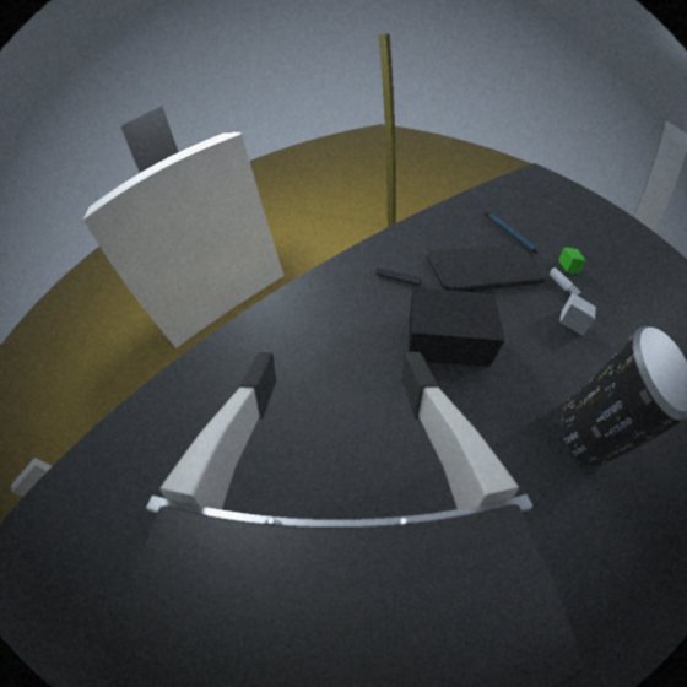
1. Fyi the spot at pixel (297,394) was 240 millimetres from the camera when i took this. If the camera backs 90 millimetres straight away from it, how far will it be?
330 millimetres
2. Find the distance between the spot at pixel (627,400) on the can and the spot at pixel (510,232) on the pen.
around 327 millimetres
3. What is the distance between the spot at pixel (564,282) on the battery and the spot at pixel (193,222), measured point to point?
around 1384 millimetres
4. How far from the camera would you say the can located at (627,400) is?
around 111 millimetres
